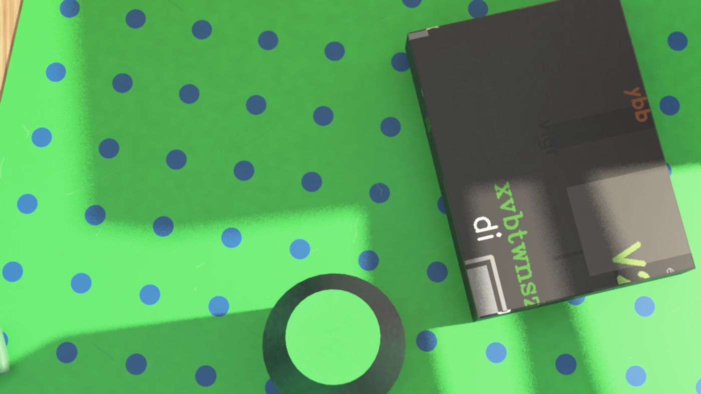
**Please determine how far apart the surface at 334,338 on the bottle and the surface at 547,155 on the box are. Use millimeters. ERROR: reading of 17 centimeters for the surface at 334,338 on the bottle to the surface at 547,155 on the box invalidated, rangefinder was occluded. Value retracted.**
~184 mm

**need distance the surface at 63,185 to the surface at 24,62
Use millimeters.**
~62 mm

